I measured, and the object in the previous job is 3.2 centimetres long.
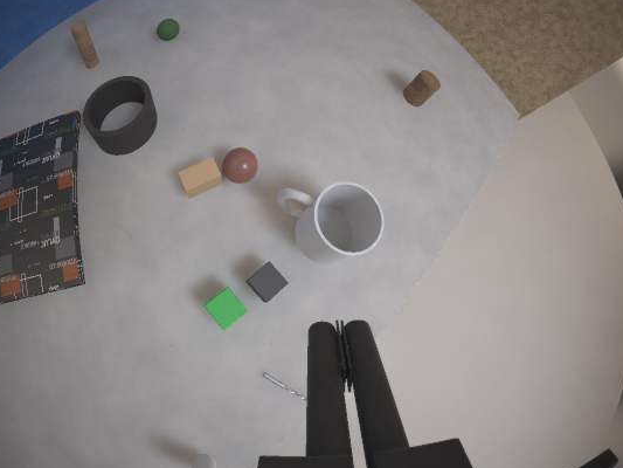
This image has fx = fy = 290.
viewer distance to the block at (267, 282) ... 30.4 centimetres
